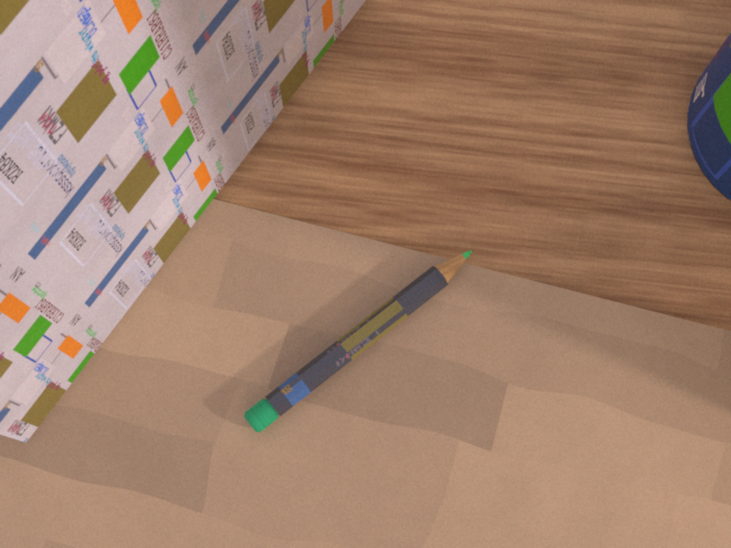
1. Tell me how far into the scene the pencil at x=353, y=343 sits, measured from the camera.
43.8 cm
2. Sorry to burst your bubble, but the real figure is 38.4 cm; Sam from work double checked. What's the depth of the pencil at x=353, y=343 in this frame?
38.4 cm
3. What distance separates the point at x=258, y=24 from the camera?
33.4 cm
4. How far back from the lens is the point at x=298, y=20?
36.3 cm
